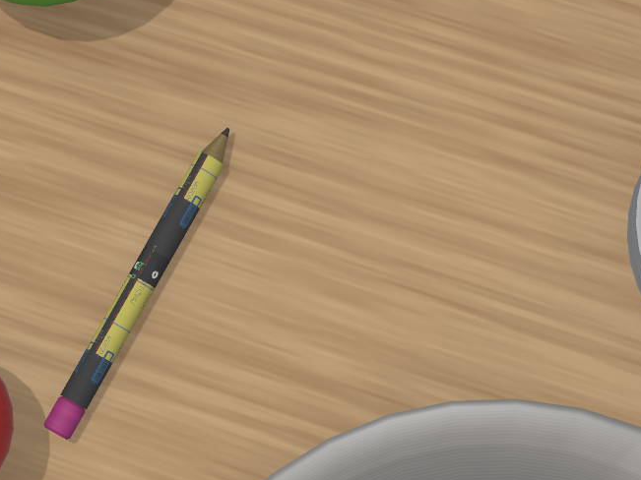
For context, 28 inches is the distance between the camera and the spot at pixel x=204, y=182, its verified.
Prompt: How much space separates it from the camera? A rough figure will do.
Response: 28 inches.

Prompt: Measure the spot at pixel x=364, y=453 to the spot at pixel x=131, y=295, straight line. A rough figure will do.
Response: About 4 inches.

